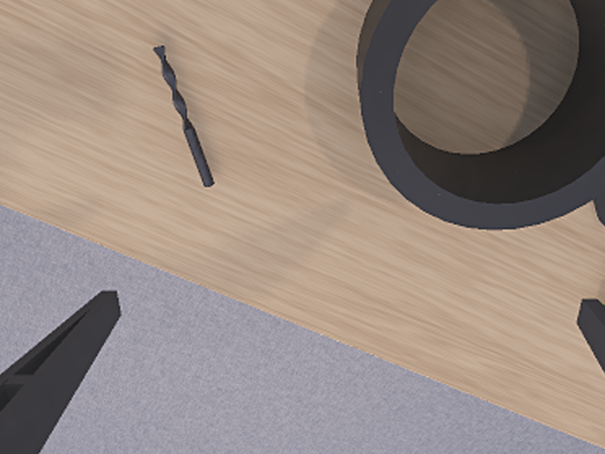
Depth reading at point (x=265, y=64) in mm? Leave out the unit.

208

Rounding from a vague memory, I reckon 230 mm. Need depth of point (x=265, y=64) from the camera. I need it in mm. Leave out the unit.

208

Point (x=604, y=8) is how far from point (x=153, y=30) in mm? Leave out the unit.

159

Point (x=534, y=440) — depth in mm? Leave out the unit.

1454

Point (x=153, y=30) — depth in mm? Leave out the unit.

205

